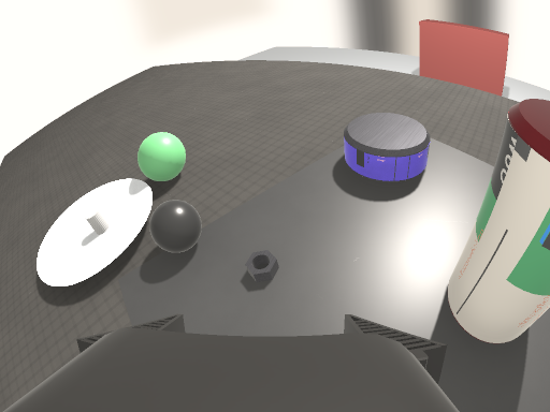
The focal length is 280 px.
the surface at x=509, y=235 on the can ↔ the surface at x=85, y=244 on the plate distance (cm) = 33.9
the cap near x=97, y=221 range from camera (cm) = 25
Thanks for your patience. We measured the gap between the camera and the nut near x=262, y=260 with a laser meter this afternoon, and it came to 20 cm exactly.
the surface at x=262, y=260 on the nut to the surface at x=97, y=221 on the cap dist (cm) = 18
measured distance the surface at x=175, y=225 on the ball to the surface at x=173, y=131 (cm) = 28.6
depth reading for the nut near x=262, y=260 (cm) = 20
